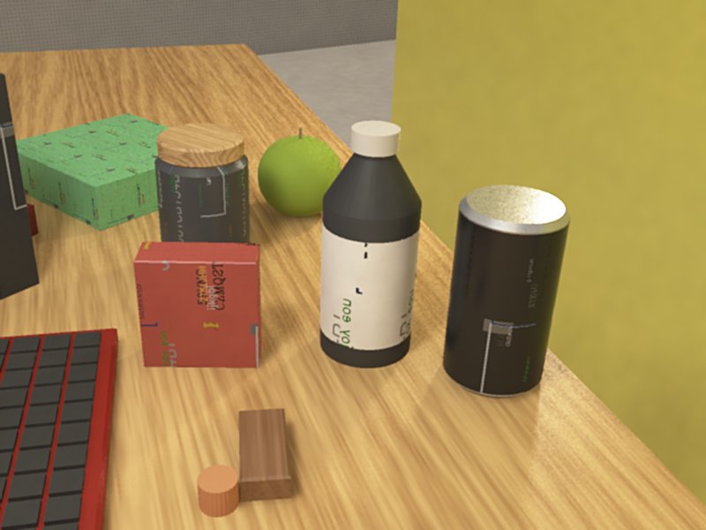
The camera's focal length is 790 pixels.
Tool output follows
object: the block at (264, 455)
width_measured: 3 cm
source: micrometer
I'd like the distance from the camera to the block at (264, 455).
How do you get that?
Physical span = 3.0 cm (as stated)
Edges: (239, 455), (287, 454)
Span in pixels = √((287 - 239)² + (455 - 454)²) = 48 px
Distance from the camera = focal length · physical span / span in pixels = 790 · 3.0 / 48 = 49.4 cm
